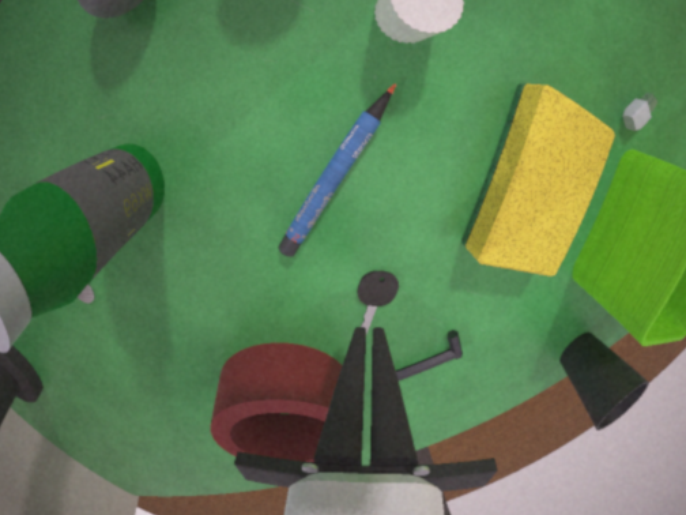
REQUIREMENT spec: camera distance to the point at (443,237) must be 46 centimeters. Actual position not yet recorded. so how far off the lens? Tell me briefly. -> 18.2 centimeters from the camera.
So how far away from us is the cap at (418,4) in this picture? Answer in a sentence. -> It's roughly 9.3 centimeters from the lens.
